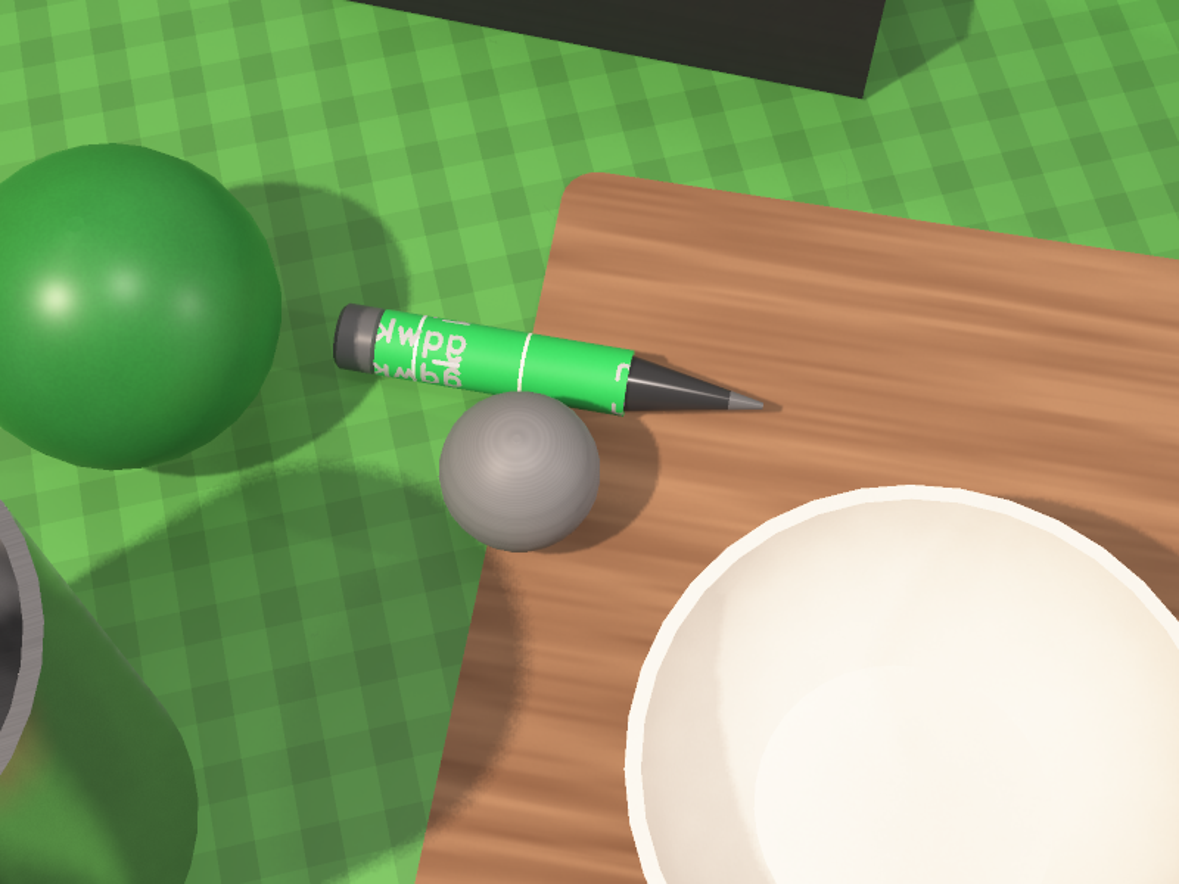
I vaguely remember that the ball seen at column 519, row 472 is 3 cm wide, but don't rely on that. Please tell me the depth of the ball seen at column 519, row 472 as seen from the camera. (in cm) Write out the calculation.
Physical size ≈ 3.2 cm
Edges: (439, 471), (599, 471)
Size in pixels = 599 − 439 = 160 px
Focal length ≈ 1820 px
Depth = focal length × physical size / size in pixels = 1820 × 3.2 / 160 = 36.4 cm
